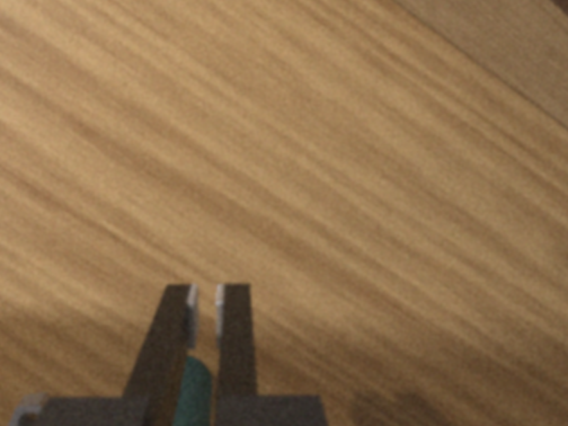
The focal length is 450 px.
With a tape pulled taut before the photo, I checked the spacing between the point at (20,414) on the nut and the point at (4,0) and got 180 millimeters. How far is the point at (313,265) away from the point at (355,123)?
approximately 67 millimeters
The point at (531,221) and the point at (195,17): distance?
approximately 178 millimeters
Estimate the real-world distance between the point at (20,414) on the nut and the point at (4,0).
180 millimeters
